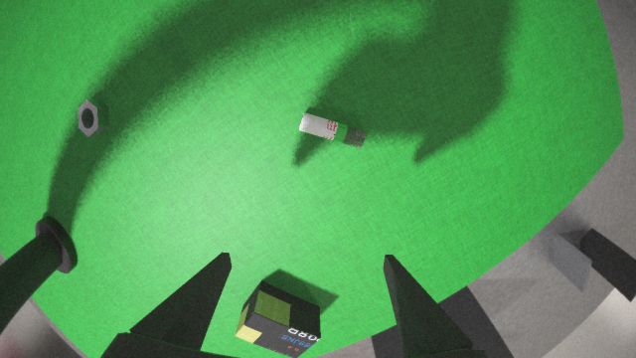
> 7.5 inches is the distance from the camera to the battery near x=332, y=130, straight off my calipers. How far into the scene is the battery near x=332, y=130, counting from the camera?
7.5 inches
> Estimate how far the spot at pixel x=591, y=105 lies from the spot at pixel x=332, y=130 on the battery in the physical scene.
14 inches
